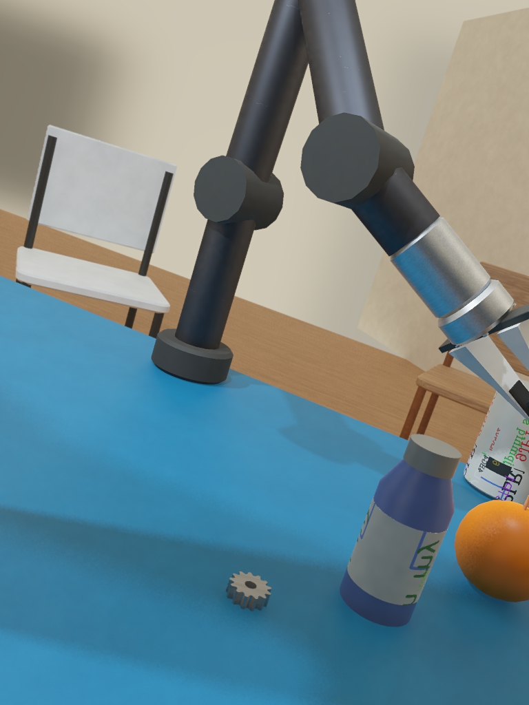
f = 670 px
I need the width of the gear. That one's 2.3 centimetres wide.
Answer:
2.3 centimetres
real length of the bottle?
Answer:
10.9 centimetres
